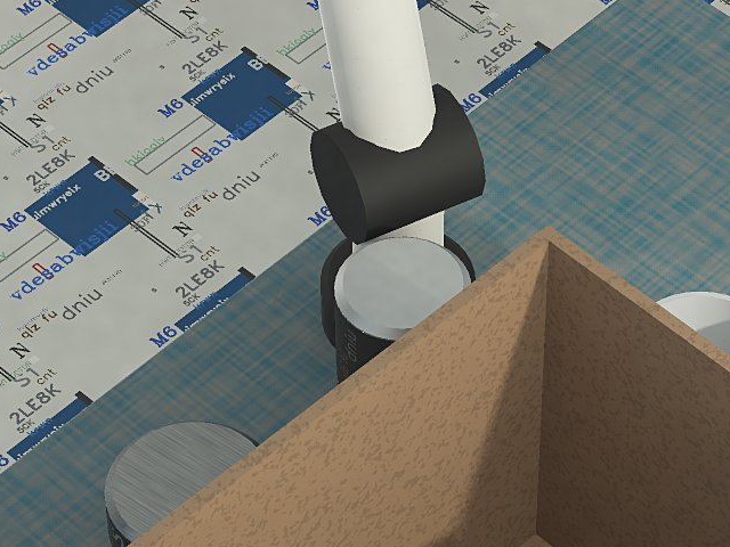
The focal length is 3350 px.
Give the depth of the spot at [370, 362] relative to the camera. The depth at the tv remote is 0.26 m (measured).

About 1.44 m.

